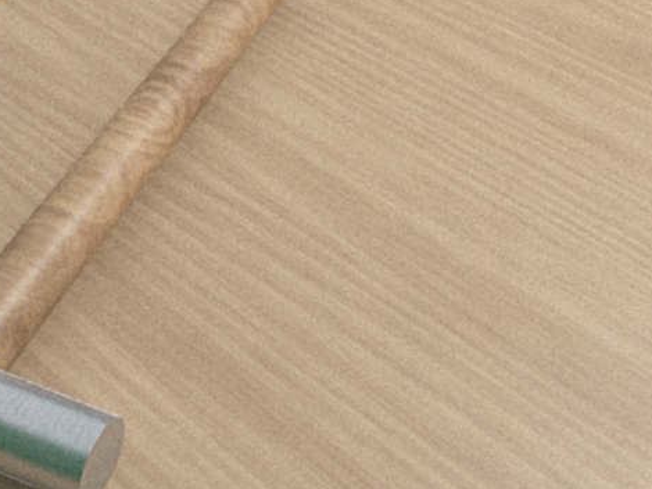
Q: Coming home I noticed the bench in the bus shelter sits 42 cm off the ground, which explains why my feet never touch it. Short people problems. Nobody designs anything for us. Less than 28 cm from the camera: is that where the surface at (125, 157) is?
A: No
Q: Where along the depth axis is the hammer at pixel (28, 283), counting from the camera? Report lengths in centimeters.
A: Roughly 32 cm
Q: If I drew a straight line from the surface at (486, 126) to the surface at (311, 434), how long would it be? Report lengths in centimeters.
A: Roughly 17 cm
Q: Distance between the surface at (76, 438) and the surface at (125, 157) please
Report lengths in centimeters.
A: Roughly 12 cm
